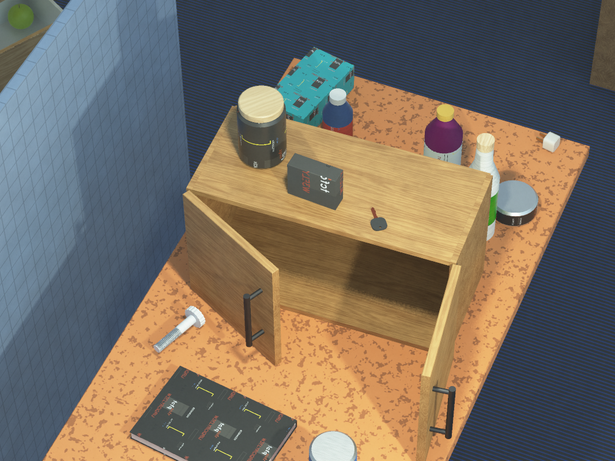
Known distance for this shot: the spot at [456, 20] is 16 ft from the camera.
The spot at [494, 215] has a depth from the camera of 10.4 ft.
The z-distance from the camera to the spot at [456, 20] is 16 ft.
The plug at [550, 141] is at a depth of 10.9 ft.
